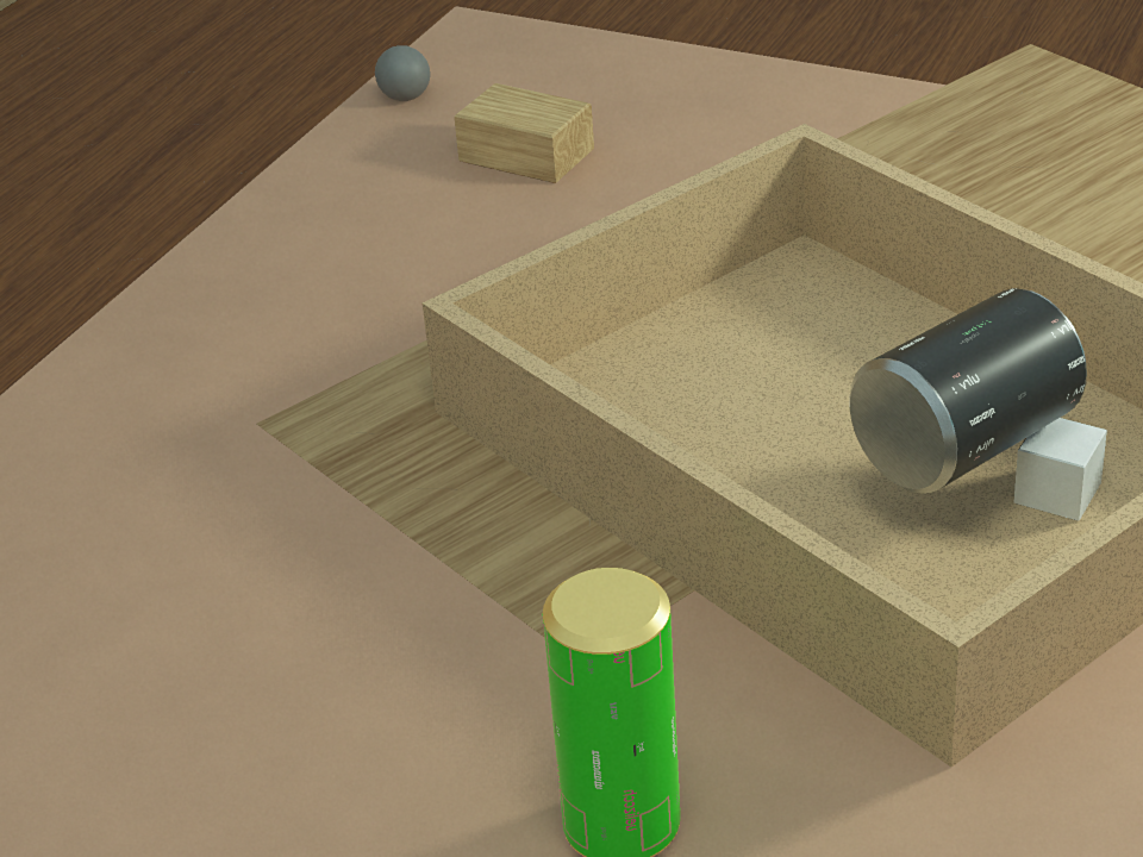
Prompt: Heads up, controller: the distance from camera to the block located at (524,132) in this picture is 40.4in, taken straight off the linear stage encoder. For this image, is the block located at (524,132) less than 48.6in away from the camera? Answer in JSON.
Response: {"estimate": true}

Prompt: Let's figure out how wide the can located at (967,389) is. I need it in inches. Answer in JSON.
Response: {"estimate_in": 2}

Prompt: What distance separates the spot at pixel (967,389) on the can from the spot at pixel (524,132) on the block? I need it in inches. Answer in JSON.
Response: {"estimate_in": 14}

